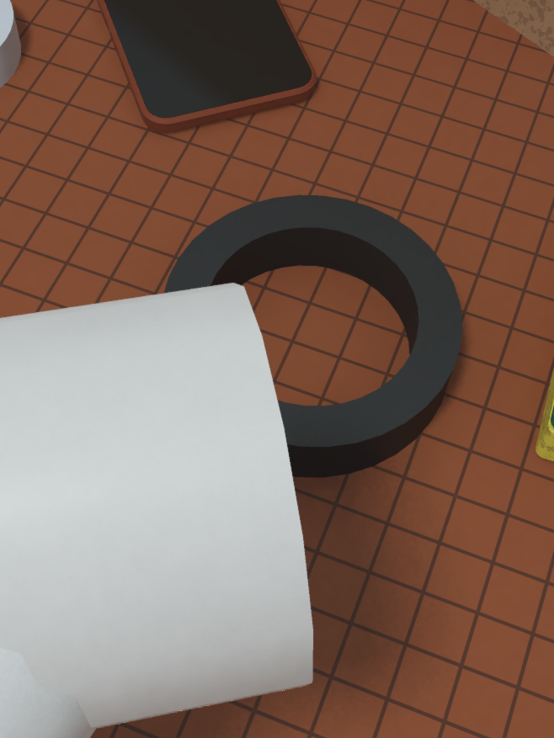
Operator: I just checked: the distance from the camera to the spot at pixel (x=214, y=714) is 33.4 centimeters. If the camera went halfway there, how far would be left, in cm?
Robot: 16.7 centimeters
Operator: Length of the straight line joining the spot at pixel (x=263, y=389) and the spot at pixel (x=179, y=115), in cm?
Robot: 29.2 centimeters
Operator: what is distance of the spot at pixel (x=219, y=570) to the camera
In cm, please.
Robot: 17.6 centimeters
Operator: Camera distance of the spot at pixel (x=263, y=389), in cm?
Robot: 18.2 centimeters
